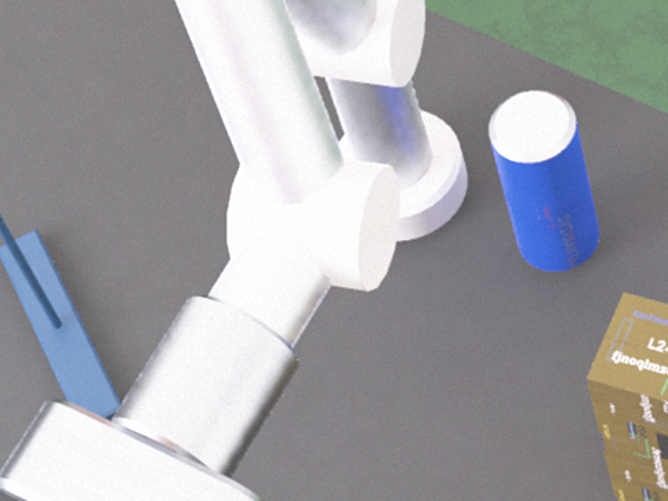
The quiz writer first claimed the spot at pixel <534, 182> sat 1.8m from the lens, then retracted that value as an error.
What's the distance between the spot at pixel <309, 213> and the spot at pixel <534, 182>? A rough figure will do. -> 0.3m.
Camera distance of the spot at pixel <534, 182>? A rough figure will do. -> 1.6m.
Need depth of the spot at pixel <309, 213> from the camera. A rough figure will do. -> 1.3m.
